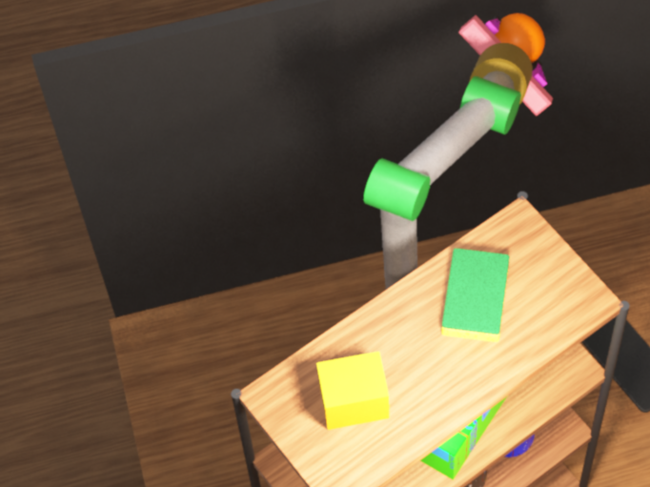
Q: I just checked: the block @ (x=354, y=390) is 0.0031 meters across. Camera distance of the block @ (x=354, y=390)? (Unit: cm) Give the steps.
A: 0.0031 meters can't be right, so I'll go by the picture.
Physical size ≈ 6.8 cm
Edges: (321, 396), (385, 384)
Size in pixels = √((385 - 321)² + (396 - 384)²) = 65 px
Focal length ≈ 1810 px
Distance from the camera = focal length · physical size / size in pixels = 1810 · 6.8 / 65 = 189.4 cm
